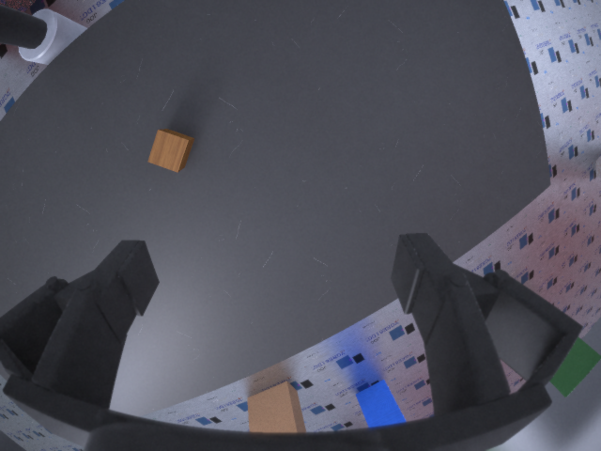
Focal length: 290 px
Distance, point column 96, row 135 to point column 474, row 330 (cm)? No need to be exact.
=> 49 centimeters.
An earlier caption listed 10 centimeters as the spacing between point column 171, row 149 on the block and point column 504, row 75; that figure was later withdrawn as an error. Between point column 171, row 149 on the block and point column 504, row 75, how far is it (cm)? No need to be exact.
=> 61 centimeters.
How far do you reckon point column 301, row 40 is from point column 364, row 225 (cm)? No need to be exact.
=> 31 centimeters.
